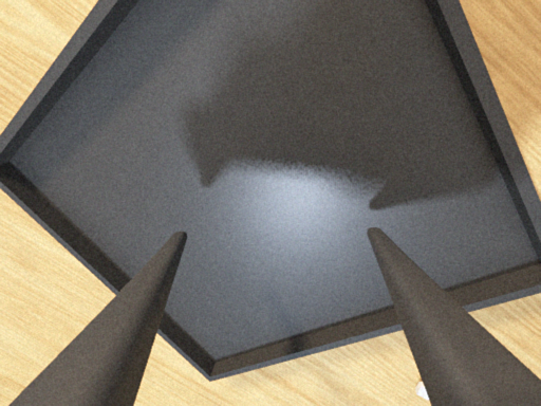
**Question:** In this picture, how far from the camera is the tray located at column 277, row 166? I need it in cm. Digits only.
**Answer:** 11.4

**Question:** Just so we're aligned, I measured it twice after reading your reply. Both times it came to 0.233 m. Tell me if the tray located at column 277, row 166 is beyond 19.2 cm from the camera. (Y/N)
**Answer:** Y.

